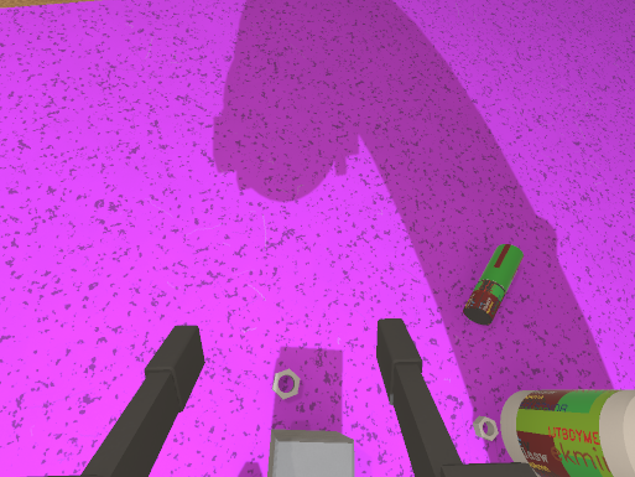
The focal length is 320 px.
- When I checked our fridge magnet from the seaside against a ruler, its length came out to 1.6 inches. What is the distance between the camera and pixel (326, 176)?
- 11.3 inches
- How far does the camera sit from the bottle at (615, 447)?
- 6 inches
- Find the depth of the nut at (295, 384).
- 7.9 inches
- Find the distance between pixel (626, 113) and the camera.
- 16.3 inches
